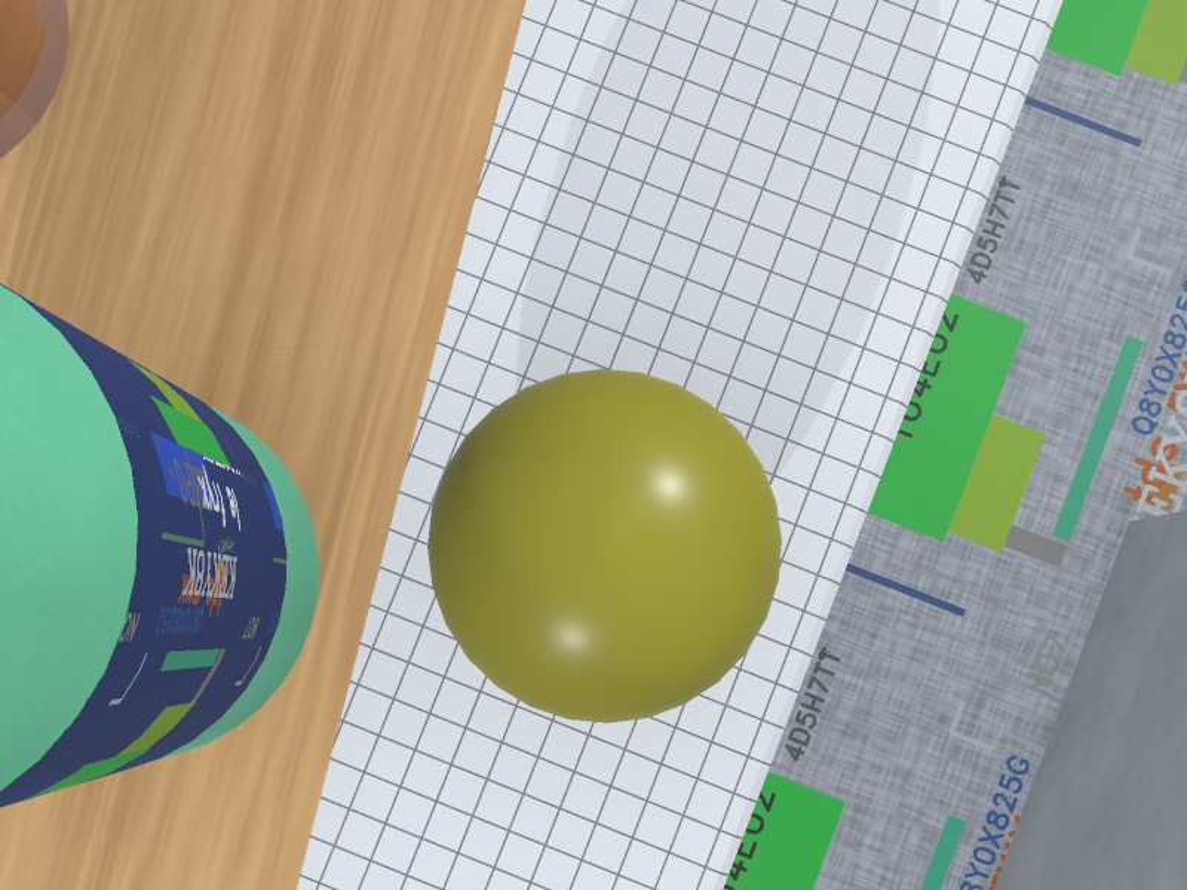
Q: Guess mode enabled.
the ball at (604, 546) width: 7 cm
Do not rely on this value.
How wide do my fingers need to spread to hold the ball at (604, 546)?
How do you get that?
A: Distance ≈ 33.2 cm
Edge pixels: (480, 421), (729, 670)
Apparent size = √((729 − 480)² + (670 − 421)²) = 352 px
Focal length ≈ 1810 px
Physical size = distance × apparent size ÷ focal length = 33.2 × 352 ÷ 1810 = 6.5 cm
